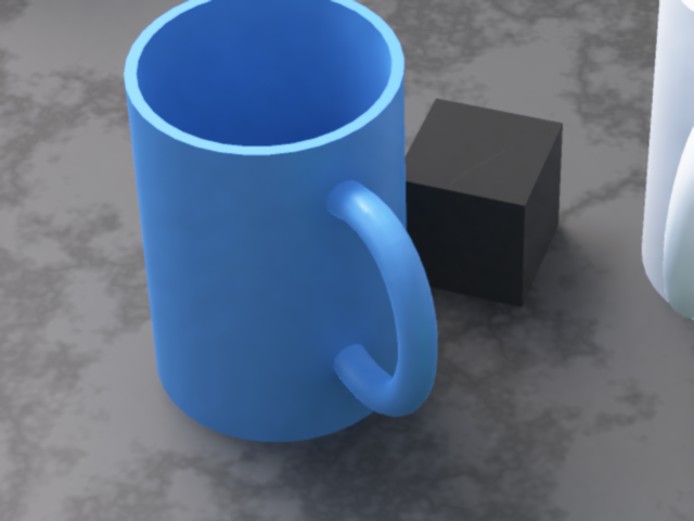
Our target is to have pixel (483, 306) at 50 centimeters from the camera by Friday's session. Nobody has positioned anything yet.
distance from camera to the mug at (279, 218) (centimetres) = 59
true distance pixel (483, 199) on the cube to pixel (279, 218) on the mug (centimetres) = 9
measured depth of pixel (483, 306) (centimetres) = 68
